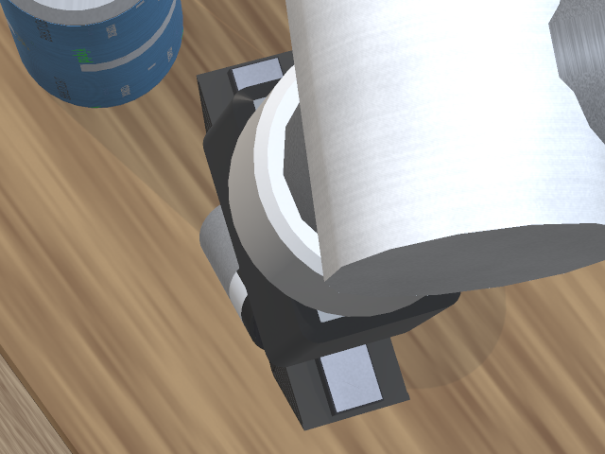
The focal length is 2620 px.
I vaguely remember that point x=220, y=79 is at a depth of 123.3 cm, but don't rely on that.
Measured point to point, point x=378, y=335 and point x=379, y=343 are 3.2 cm apart.
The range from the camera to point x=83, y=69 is 96.6 cm.
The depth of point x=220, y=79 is 77.7 cm.
